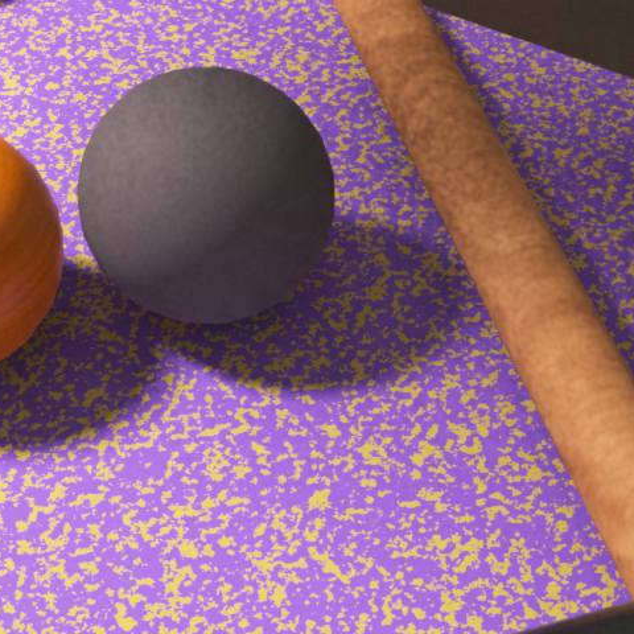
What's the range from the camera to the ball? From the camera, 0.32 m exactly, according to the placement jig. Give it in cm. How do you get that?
Distance = 32.0 cm (as stated)
No estimate is needed, so the answer is 32.0 cm.
